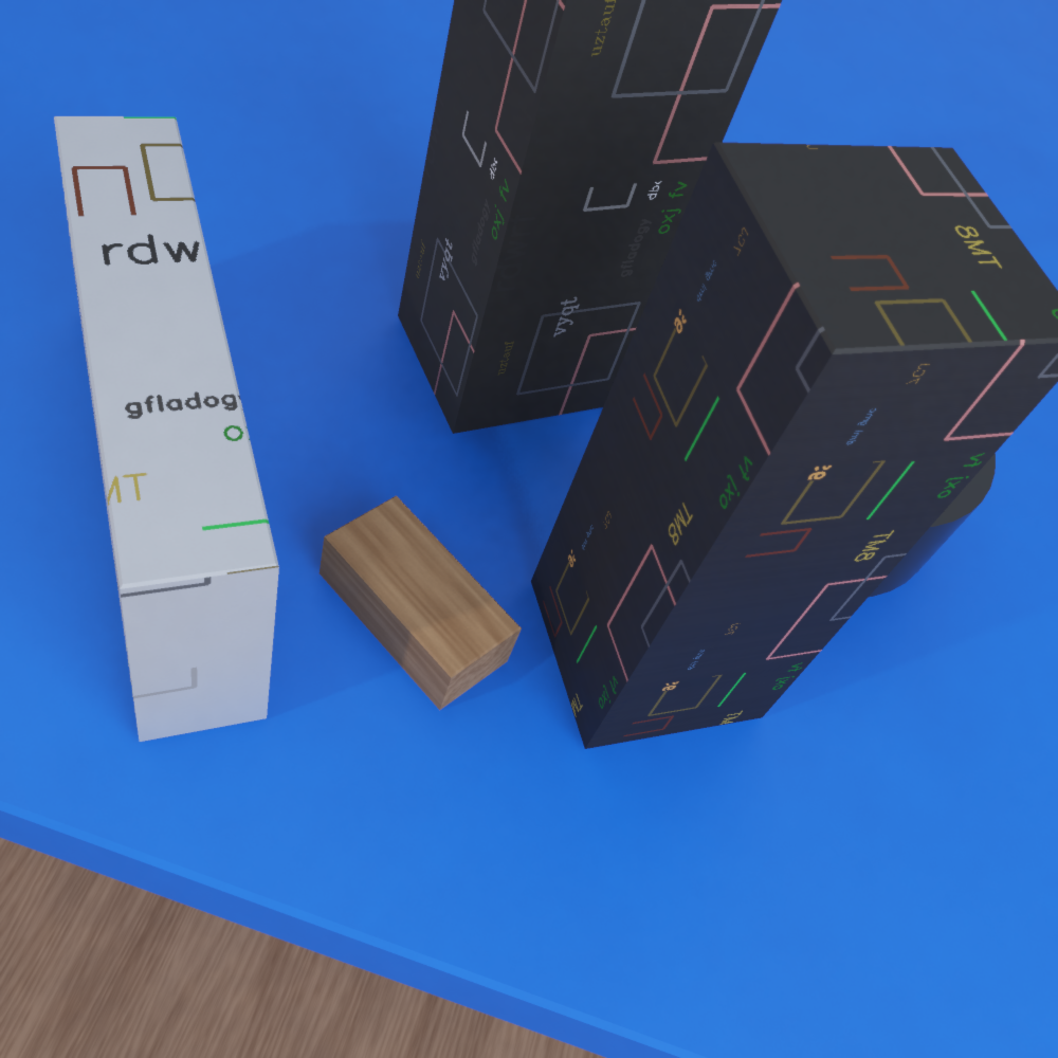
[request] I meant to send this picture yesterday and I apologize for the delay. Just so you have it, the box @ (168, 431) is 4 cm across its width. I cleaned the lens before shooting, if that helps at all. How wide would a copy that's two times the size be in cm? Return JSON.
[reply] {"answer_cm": 8}
